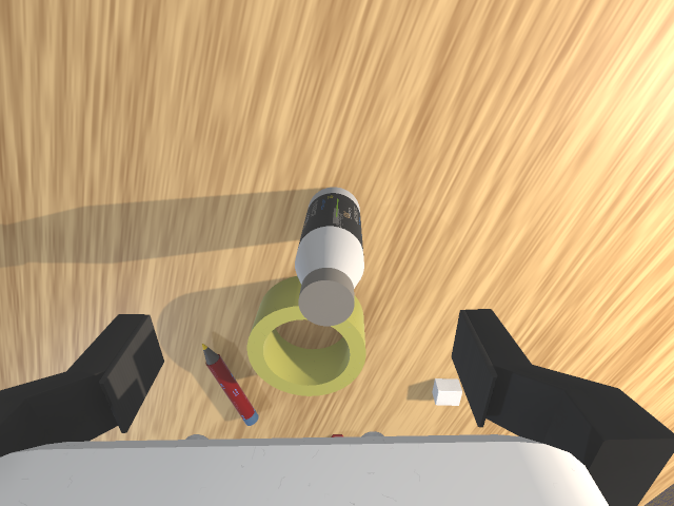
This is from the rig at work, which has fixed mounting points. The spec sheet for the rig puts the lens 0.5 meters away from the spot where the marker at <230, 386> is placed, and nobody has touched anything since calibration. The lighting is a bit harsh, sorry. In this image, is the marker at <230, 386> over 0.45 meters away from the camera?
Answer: Yes
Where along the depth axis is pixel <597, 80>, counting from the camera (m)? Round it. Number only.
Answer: 0.33
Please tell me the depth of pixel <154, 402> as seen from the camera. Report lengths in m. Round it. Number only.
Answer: 0.55
